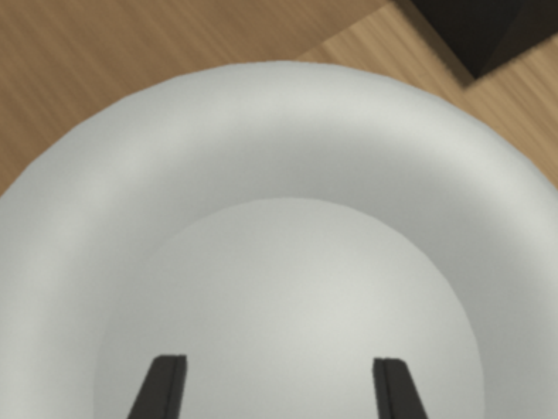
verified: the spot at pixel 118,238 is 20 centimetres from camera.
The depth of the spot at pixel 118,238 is 20 centimetres.
